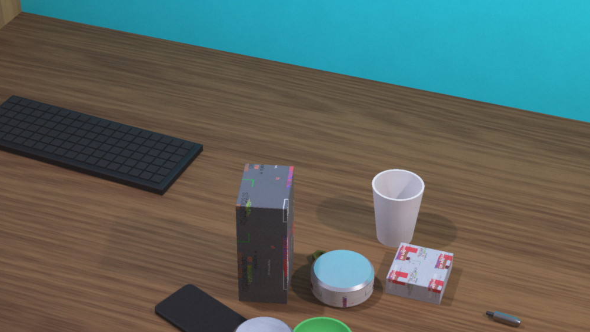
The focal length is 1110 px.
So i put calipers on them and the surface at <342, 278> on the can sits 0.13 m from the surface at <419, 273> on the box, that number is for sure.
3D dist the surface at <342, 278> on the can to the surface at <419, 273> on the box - 0.13 m.
